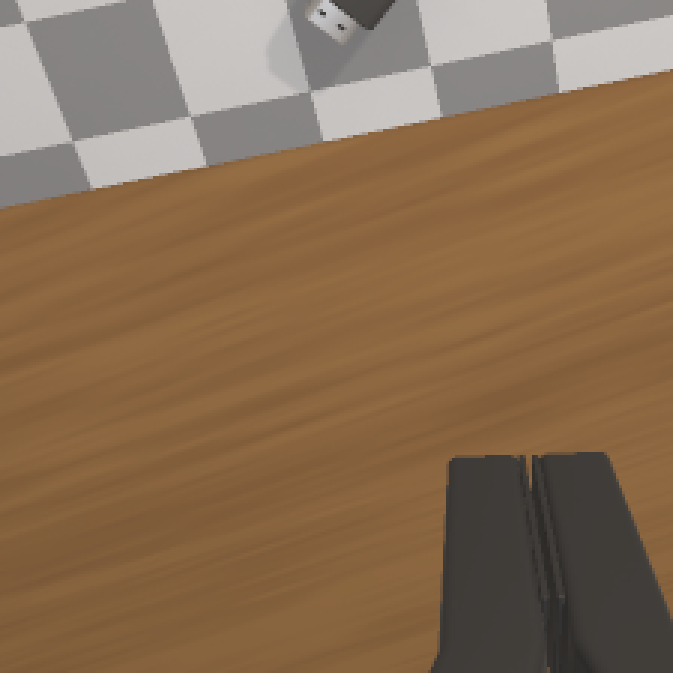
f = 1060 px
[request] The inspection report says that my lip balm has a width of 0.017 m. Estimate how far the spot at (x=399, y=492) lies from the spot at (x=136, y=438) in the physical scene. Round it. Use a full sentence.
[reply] Measured in 3D, the distance from the spot at (x=136, y=438) to the spot at (x=399, y=492) is 0.08 m.
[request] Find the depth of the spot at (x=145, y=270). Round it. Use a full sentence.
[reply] Measured from the camera, the spot at (x=145, y=270) is 0.3 m away.
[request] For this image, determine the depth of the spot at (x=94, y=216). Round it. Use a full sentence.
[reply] The spot at (x=94, y=216) is at a depth of 0.29 m.
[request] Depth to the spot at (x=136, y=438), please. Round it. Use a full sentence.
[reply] The spot at (x=136, y=438) sits 0.33 m from the camera.
